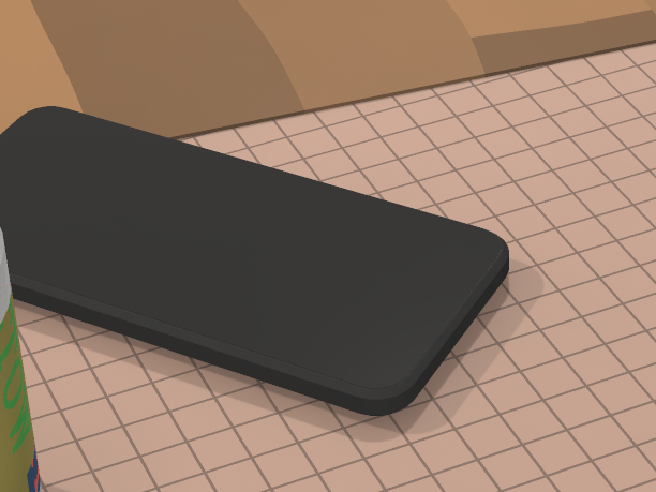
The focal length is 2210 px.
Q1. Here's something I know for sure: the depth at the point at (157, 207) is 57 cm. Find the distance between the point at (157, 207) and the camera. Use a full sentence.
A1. Seen from the camera, the point at (157, 207) lies at a depth of 57 cm.

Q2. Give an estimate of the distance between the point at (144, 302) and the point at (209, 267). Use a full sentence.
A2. The direct distance between the point at (144, 302) and the point at (209, 267) works out to 2 cm.

